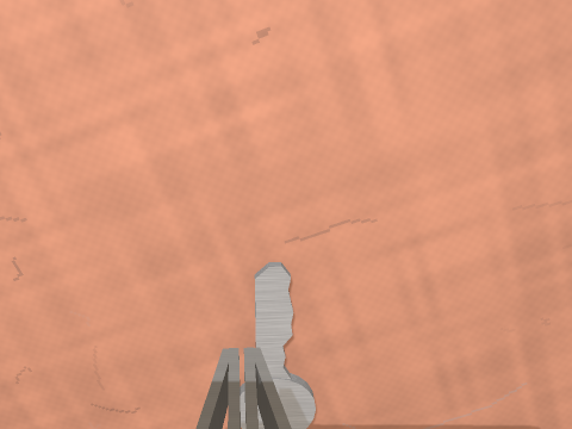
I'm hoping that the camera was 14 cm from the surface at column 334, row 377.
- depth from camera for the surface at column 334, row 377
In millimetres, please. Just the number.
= 148
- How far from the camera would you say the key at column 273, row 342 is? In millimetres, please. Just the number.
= 139
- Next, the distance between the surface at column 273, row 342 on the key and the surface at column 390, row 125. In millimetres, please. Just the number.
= 56
